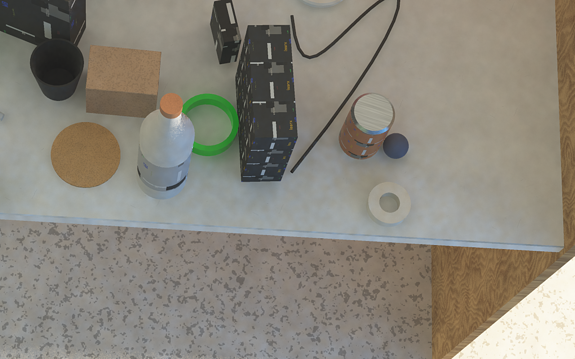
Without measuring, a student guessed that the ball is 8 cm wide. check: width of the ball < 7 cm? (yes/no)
Yes.
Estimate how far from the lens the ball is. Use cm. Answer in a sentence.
The ball sits 219 cm from the camera.
